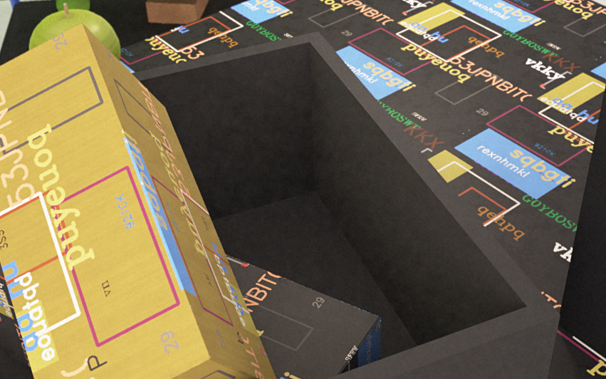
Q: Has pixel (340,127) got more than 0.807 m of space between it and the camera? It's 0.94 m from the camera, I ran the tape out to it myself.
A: yes
